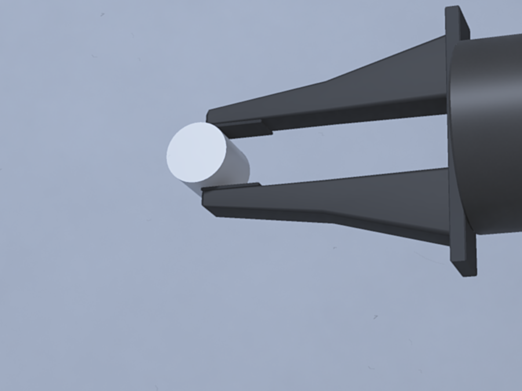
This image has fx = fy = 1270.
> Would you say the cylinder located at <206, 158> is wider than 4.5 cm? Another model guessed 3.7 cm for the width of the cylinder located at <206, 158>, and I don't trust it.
no
